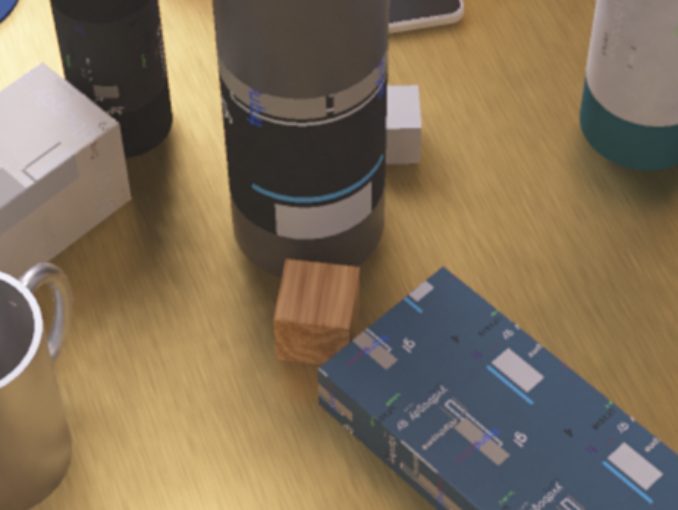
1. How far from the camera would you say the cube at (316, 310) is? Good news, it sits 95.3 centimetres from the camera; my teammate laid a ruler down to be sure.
The answer is 95.3 centimetres.
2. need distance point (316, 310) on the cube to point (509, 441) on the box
12.7 centimetres
